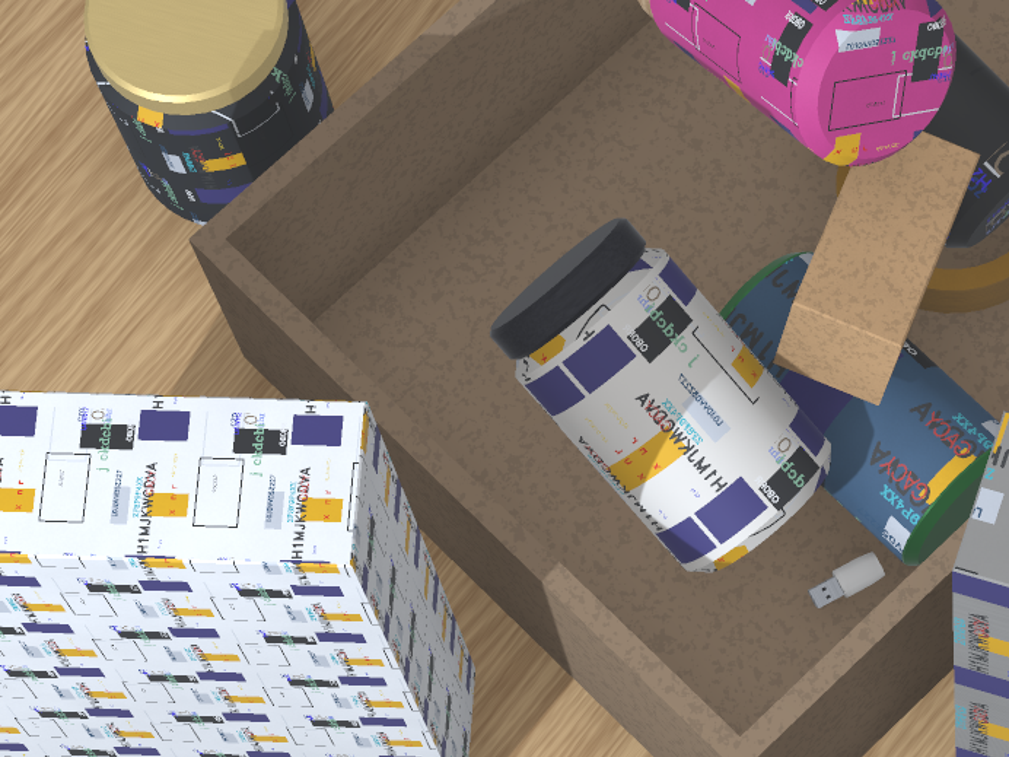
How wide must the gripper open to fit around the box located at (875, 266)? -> The box located at (875, 266): about 0.04 m.
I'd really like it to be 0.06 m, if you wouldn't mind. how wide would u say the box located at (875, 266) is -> roughly 0.04 m
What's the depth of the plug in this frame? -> I'd estimate 1.56 m.
